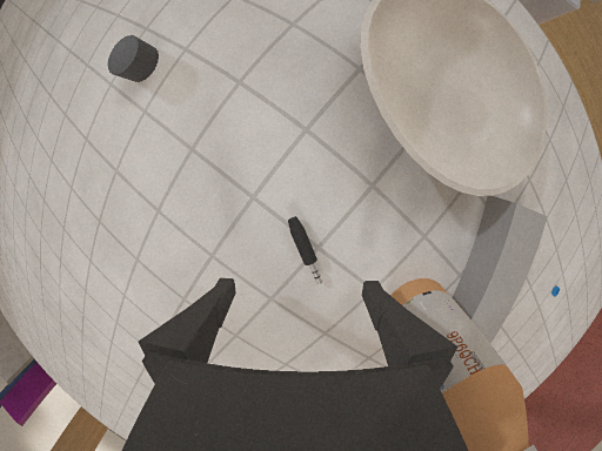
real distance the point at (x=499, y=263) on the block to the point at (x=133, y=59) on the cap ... 0.221 meters
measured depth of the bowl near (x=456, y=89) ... 0.092 meters
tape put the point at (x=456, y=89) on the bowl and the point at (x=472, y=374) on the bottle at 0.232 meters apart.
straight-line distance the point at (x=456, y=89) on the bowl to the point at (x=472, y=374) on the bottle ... 0.232 meters
